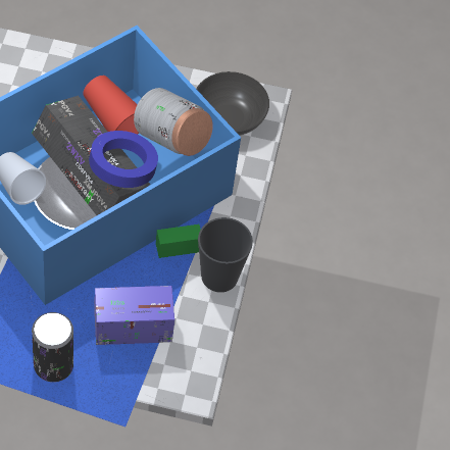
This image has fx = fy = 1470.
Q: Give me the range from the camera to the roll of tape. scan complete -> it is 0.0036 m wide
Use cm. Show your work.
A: 0.0036 m can't be right, so I'll go by the picture.
True size ~ 11.1 cm
Edge pixels: (91, 151), (156, 167)
Apparent size = sqrt((156 - 91)**2 + (167 - 151)**2) = 67 px
Depth = focal length * true size / apparent size = 1470 * 11.1 / 67 = 243.5 cm
